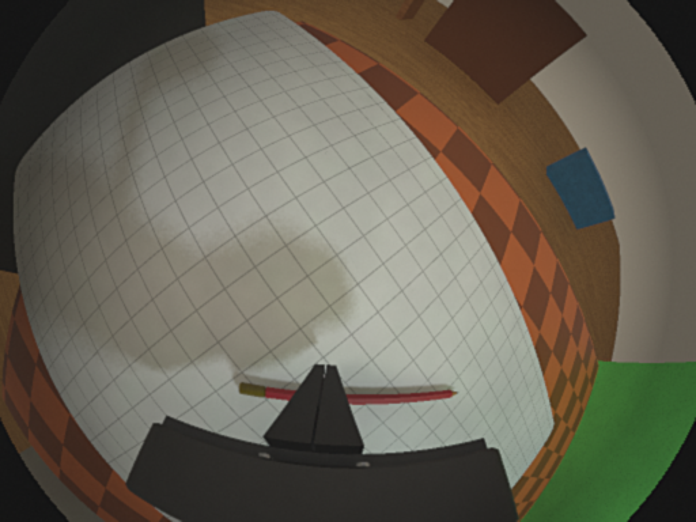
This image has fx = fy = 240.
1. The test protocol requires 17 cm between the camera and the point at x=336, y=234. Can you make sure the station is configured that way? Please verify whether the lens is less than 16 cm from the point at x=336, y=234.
Yes.
